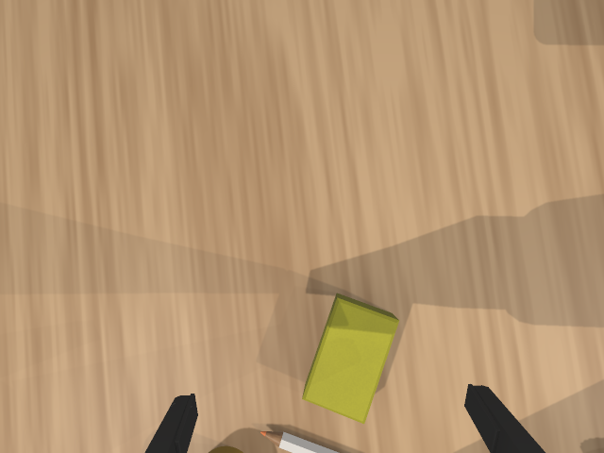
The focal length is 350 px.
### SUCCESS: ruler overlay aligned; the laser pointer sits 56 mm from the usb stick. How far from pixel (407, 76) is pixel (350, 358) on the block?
139 mm

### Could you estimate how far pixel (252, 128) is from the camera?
183 mm

